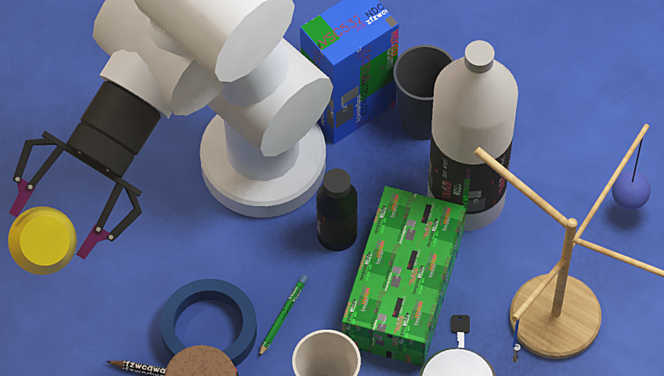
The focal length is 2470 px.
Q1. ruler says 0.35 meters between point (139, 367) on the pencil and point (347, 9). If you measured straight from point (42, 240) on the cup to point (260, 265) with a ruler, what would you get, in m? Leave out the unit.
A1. 0.27

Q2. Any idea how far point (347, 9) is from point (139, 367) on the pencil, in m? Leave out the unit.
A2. 0.35

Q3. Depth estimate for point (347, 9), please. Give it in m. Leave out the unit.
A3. 2.09

